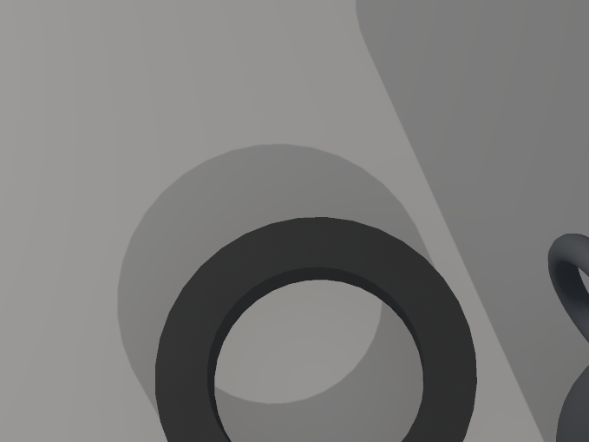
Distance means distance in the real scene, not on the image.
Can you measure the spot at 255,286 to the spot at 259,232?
About 1.9 cm.
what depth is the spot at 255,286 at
About 55.2 cm.
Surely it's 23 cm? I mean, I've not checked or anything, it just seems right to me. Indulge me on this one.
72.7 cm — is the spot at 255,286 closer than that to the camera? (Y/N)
Y.
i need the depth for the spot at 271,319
About 57.3 cm.
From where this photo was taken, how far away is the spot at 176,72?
About 59.7 cm.
